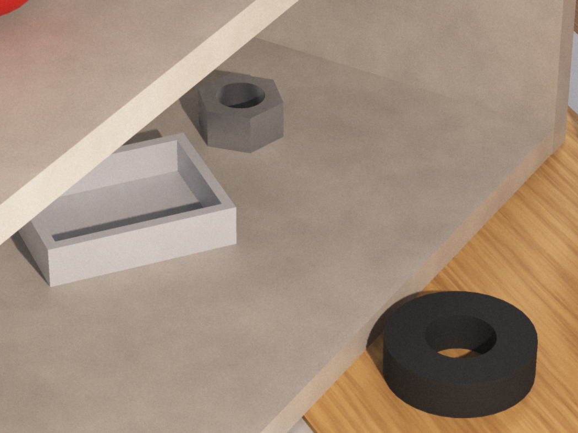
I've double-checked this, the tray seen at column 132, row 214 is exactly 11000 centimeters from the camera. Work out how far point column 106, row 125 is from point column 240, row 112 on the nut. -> Around 36.3 centimeters, point to point.
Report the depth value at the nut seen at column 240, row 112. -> Estimated at 123.4 centimeters.
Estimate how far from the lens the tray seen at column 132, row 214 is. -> 11000 centimeters can't be right. It looks like about 119.1 centimeters.
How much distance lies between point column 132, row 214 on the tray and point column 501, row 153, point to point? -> Looks like 18.8 centimeters.
